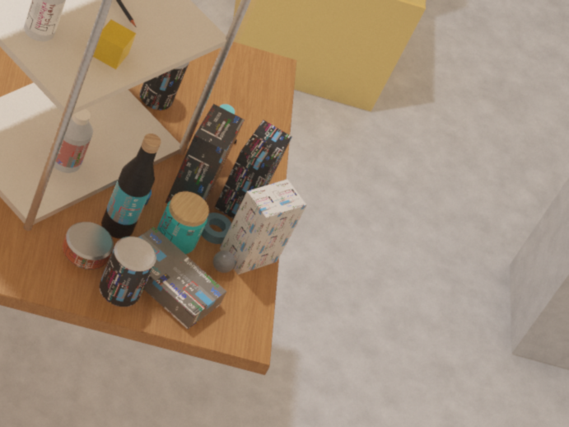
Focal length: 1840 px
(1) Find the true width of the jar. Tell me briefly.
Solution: The jar has a width of 0.07 meters.
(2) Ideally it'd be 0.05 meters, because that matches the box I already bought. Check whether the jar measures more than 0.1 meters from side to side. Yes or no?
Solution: no
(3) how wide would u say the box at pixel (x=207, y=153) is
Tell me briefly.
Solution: For the box at pixel (x=207, y=153), the width is 0.07 meters.
